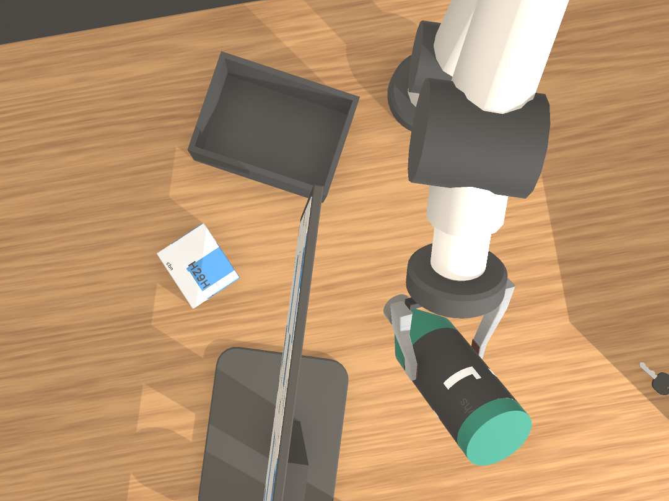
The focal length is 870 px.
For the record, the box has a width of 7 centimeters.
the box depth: 109 centimeters
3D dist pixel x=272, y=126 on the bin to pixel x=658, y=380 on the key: 59 centimeters
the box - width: 7 centimeters
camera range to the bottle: 72 centimeters
